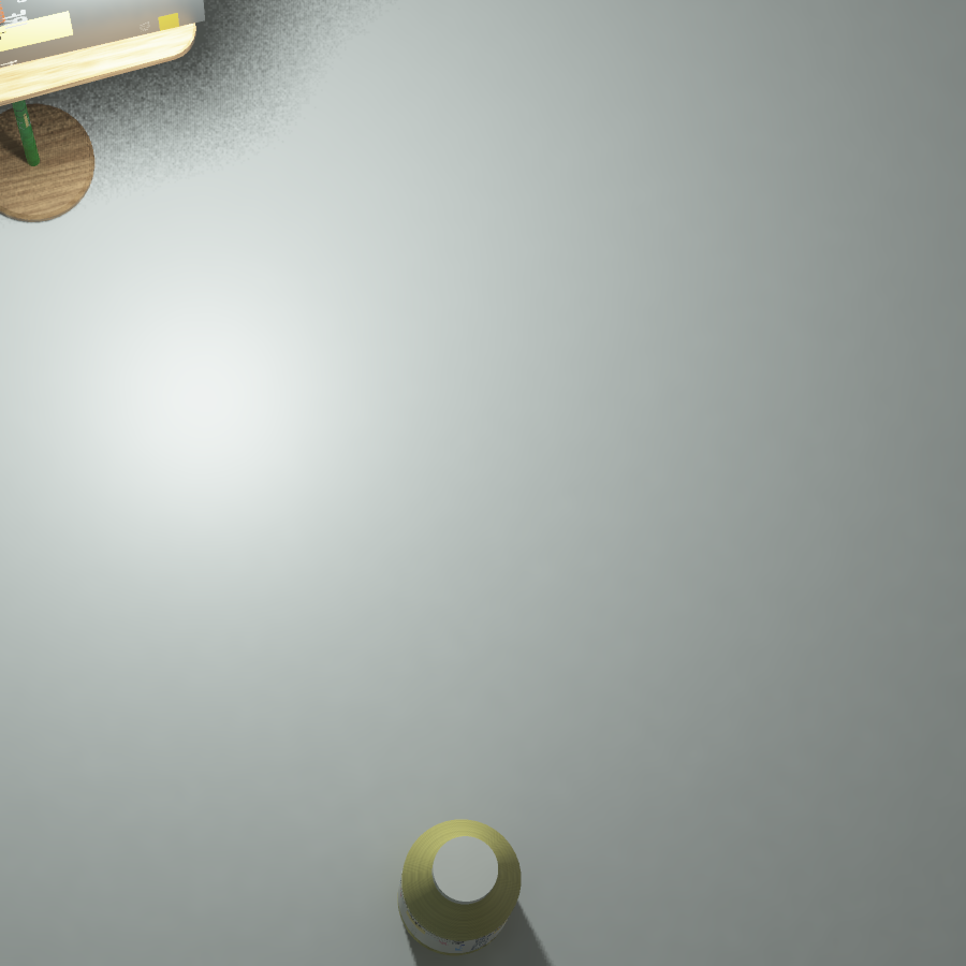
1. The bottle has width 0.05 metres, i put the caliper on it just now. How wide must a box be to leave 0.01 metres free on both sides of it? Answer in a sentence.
It works out to 0.07 metres.
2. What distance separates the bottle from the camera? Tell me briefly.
1.49 metres from the camera.
